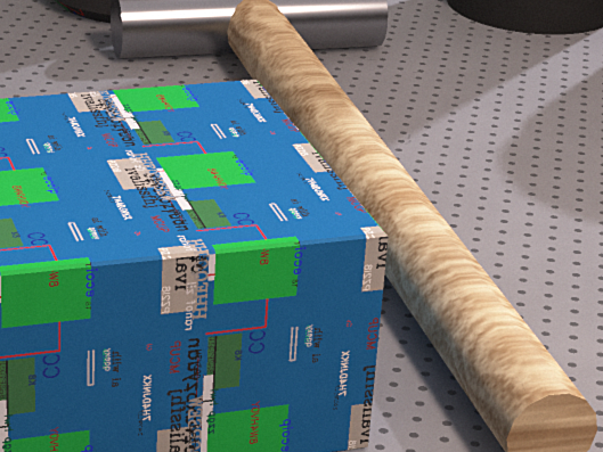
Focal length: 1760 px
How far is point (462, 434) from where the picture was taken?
Roughly 47.5cm.
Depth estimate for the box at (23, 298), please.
Close to 41.1cm.
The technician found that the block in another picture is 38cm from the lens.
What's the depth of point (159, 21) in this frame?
About 69.5cm.
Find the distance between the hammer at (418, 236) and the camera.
Close to 52.5cm.
